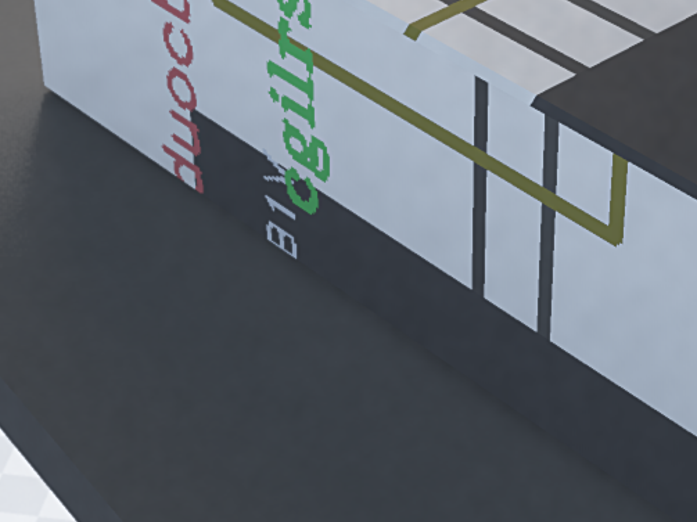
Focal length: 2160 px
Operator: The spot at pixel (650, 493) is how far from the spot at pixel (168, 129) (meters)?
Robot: roughly 0.074 m
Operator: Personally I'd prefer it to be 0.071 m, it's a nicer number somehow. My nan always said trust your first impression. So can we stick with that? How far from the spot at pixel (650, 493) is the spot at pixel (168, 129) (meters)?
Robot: roughly 0.074 m
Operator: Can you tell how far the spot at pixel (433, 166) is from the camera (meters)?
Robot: roughly 0.206 m
